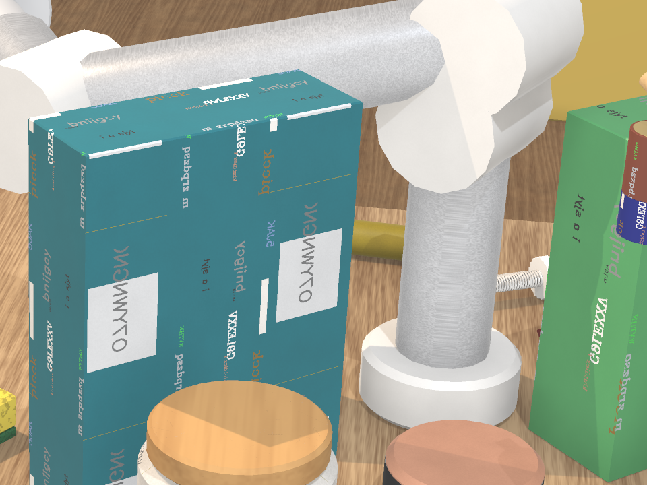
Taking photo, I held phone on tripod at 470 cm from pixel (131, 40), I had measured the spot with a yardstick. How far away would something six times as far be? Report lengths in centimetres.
2820 cm
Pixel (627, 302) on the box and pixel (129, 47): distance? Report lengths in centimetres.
35.8 cm
